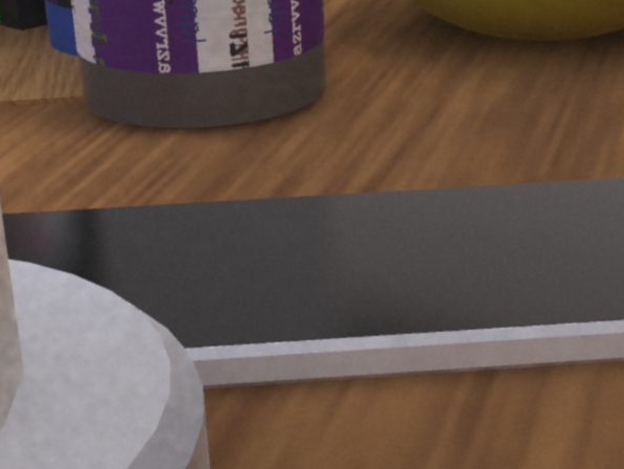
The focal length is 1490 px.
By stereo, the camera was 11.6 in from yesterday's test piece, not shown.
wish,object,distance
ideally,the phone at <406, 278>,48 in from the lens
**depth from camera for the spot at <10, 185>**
14.5 in

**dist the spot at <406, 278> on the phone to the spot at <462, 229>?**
1.1 in

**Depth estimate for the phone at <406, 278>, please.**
11.2 in

